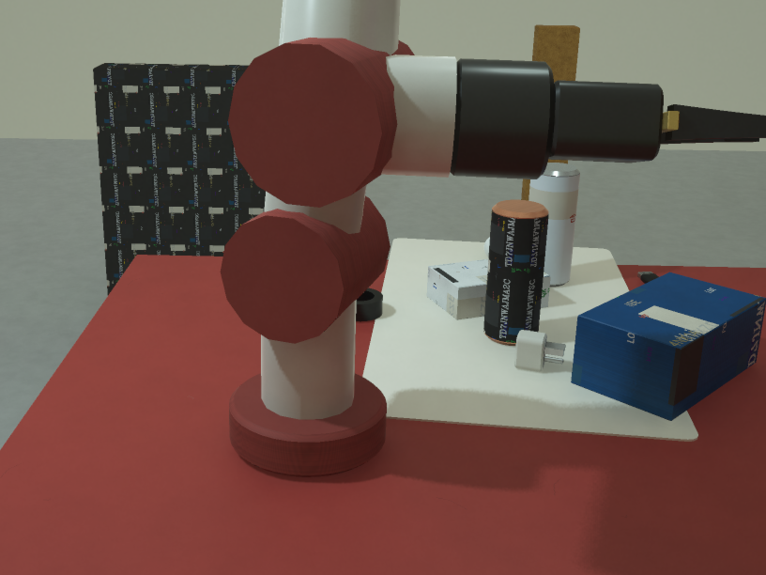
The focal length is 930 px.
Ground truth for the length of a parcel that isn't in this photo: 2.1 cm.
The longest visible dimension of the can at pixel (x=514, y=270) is 14 cm.
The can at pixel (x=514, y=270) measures 5.1 cm across.
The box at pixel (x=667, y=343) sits 75.3 cm from the camera.
